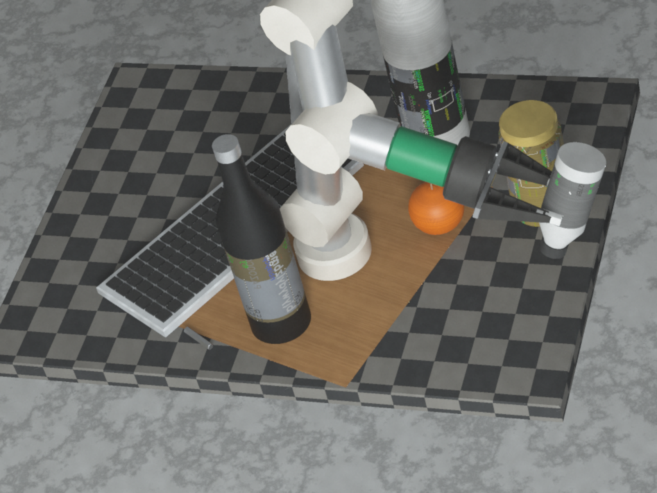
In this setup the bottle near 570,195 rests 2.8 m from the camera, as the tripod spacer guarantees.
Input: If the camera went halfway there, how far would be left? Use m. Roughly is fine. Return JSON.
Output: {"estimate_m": 1.4}
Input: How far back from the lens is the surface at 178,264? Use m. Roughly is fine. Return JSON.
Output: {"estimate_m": 3.3}
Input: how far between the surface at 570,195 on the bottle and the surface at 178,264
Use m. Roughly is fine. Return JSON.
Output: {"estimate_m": 0.8}
